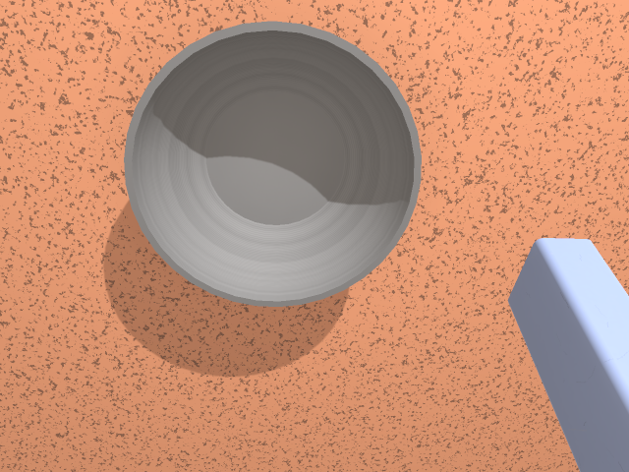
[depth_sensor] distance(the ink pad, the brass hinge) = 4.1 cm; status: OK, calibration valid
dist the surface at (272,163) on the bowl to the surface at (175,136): 4 cm
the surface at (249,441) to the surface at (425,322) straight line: 13 cm
